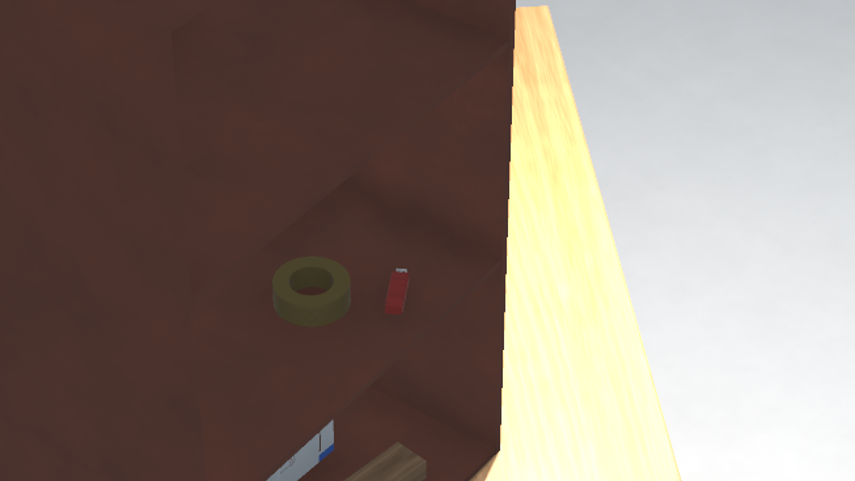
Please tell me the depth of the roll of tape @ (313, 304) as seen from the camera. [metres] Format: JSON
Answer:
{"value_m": 1.62}
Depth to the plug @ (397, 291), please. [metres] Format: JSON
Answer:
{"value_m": 1.65}
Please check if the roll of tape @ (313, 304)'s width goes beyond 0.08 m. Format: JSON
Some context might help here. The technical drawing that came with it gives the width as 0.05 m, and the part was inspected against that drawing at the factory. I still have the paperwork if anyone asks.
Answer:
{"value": false}
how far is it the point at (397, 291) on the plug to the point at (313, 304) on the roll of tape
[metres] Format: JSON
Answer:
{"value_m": 0.06}
